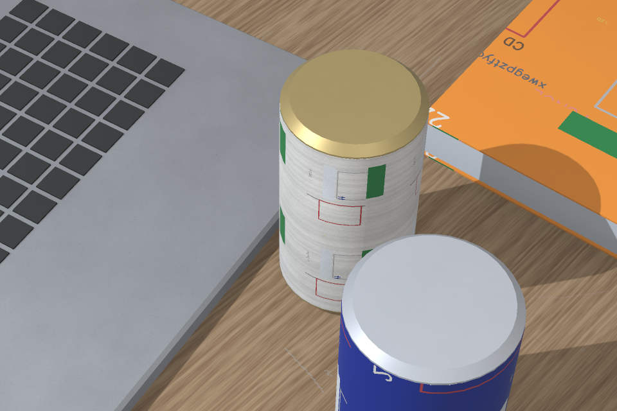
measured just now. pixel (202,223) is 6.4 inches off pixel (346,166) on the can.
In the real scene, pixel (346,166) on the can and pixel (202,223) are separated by 6.4 inches, point to point.
